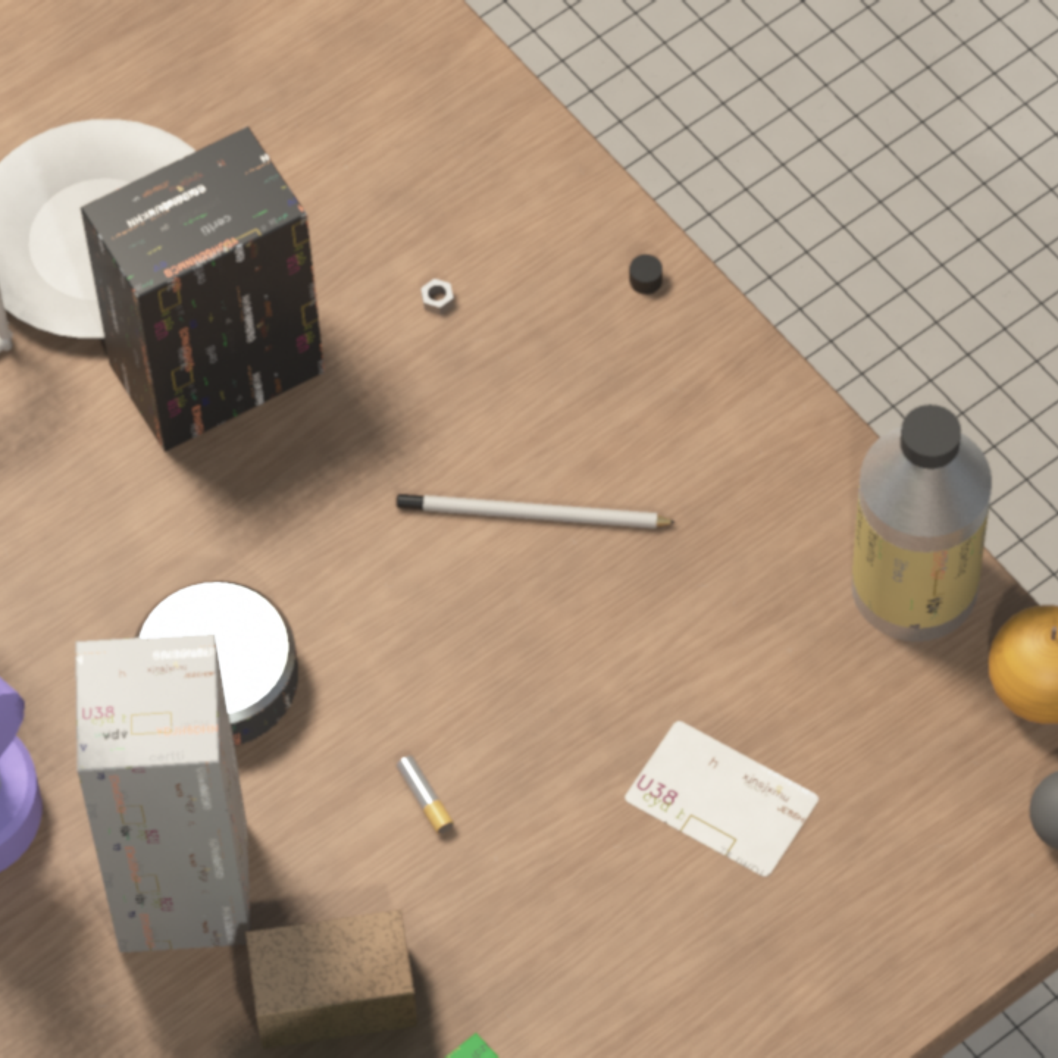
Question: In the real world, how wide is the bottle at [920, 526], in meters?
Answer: 0.07 meters

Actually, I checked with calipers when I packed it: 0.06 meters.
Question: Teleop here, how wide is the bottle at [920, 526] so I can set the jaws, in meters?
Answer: 0.06 meters

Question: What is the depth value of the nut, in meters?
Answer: 2.35 meters

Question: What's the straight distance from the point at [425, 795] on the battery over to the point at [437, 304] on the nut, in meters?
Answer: 0.27 meters

